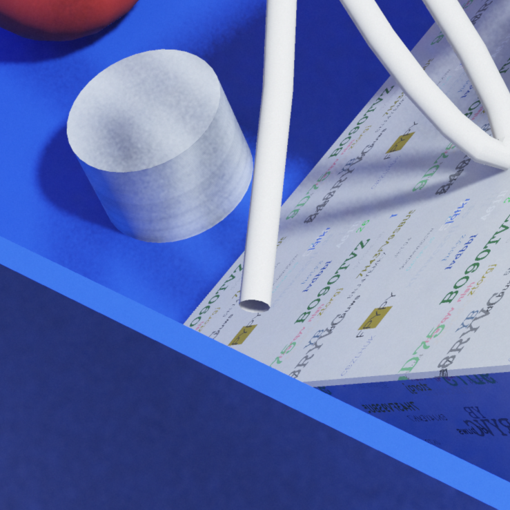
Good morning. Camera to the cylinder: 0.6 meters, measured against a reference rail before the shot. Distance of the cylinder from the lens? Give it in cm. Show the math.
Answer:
Distance from the camera ≈ 60.0 cm (as stated)
There's nothing to calculate: the depth is 60.0 cm.
